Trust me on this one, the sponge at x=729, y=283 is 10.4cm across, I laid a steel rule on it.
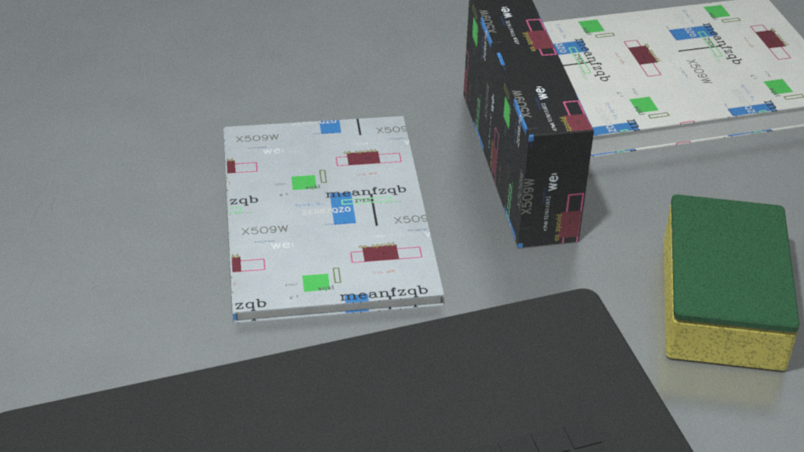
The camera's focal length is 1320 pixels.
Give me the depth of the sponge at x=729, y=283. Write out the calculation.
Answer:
Real size: about 10.4 cm (your figure)
Endpoints: (664, 275), (794, 289)
Size in pixels = sqrt((794 - 664)^2 + (289 - 275)^2) = 131 px
Distance from the camera = focal length * real size / size in pixels = 1320 * 10.4 / 131 = 104.8 cm
